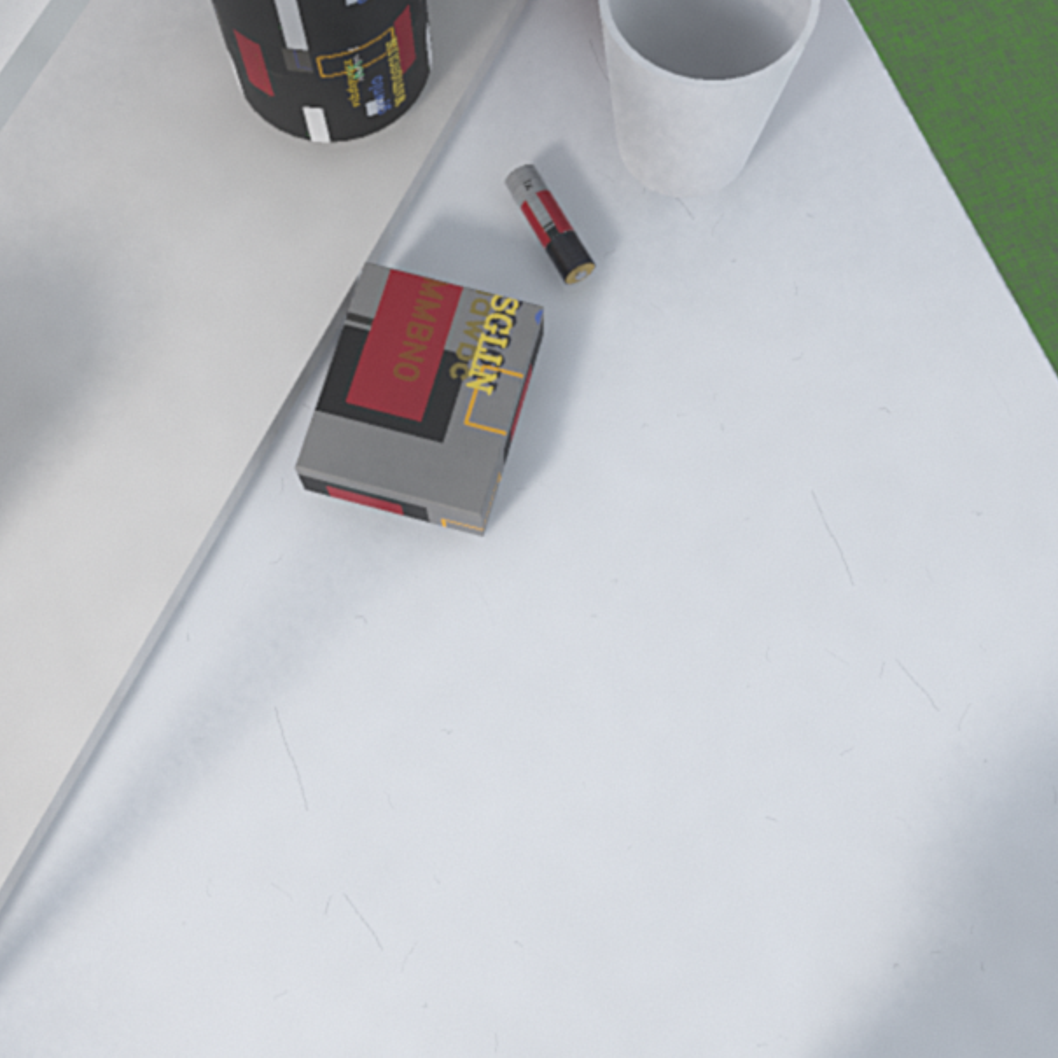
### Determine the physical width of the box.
~2.8 inches

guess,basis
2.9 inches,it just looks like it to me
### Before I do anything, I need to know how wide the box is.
~2.8 inches

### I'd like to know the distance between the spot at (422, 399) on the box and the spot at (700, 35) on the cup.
~7.4 inches

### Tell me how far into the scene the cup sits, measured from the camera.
~24 inches

